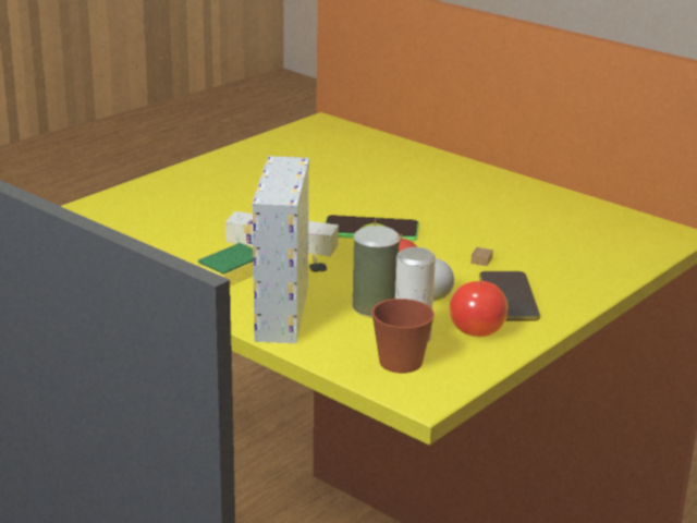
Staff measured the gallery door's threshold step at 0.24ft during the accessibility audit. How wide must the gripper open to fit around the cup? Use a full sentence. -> The width across the cup works out to 0.2ft.
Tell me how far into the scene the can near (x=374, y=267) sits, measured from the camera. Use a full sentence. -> In camera coordinates, the can near (x=374, y=267) has a depth of 6.2ft.
